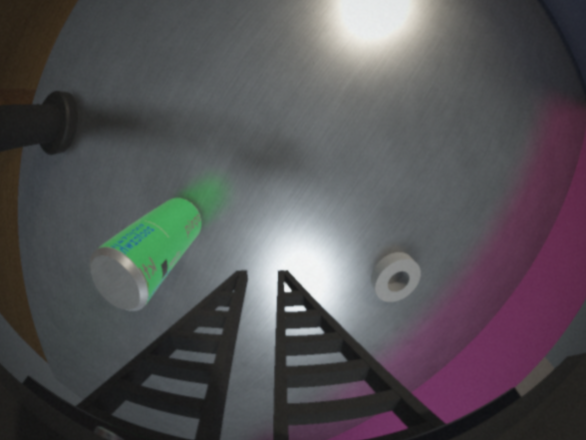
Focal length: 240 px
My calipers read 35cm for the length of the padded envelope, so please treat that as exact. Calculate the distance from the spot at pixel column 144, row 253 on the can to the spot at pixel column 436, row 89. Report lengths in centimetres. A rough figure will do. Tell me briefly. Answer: My estimate is 33cm.
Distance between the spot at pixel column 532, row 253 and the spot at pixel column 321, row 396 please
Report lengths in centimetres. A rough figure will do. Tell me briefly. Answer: 54cm
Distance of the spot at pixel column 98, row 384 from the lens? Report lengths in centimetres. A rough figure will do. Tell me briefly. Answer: Around 41cm.
